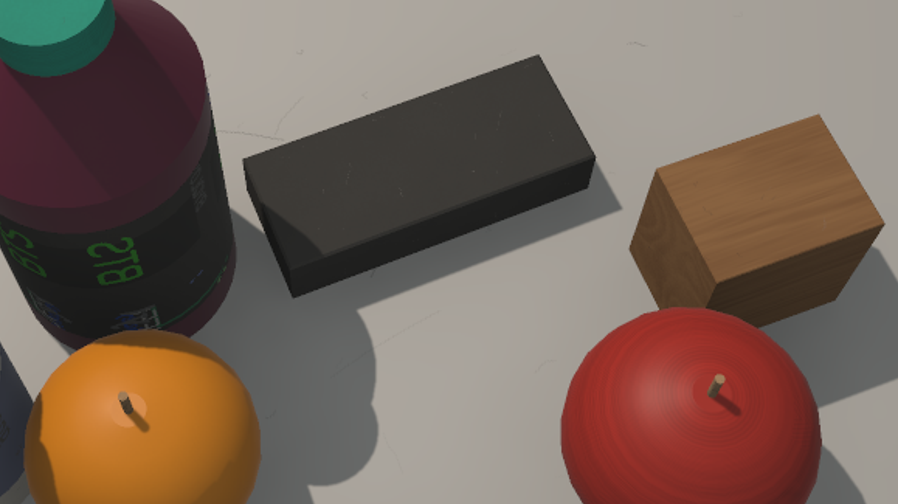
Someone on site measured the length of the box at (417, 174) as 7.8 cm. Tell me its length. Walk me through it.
True size: about 7.8 cm (given)
Answer: 7.8 cm
